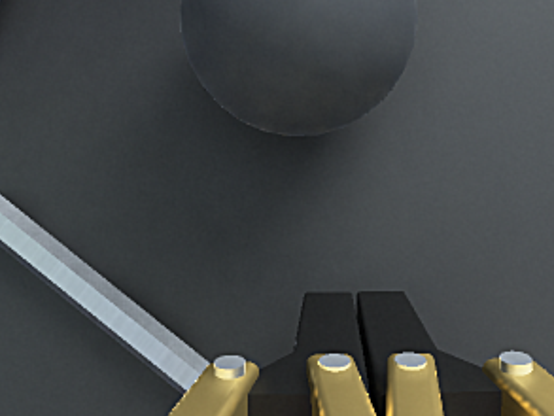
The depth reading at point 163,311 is 6 inches.
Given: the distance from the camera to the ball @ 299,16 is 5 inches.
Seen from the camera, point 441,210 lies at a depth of 7 inches.
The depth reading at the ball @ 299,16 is 5 inches.
